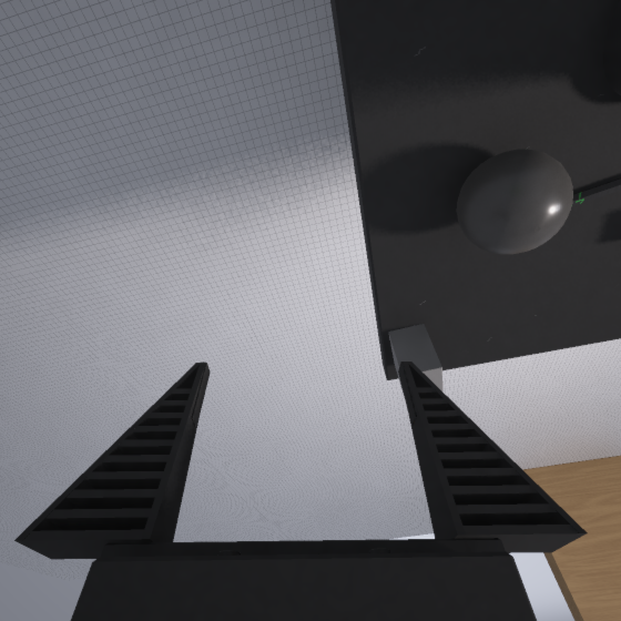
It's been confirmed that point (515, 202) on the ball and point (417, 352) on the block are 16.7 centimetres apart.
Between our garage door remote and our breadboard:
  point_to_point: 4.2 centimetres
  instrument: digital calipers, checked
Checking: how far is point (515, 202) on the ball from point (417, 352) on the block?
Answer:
16.7 centimetres.
